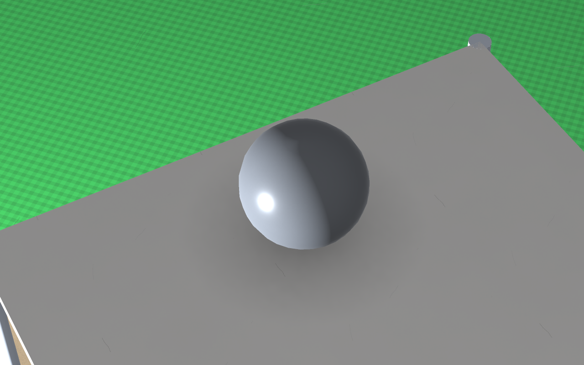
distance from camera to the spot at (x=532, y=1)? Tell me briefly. Maybe 167 centimeters.
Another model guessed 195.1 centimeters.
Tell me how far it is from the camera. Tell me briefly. Estimated at 167 centimeters.
